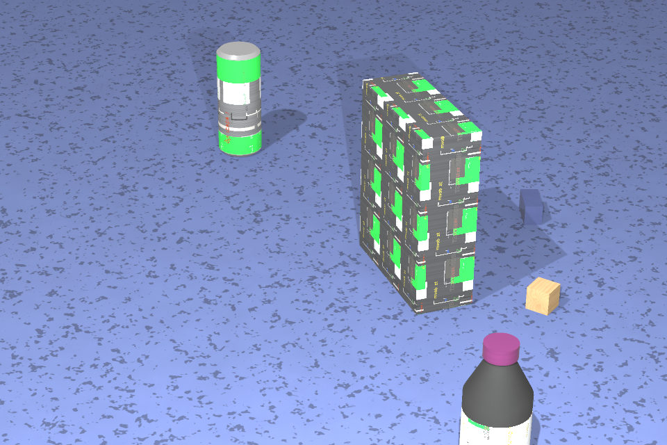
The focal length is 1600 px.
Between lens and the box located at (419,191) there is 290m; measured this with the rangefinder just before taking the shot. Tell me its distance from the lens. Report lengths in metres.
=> That 290m doesn't fit this picture. I'd estimate 1.6m.
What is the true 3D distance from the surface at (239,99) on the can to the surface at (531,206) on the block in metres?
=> 0.4m
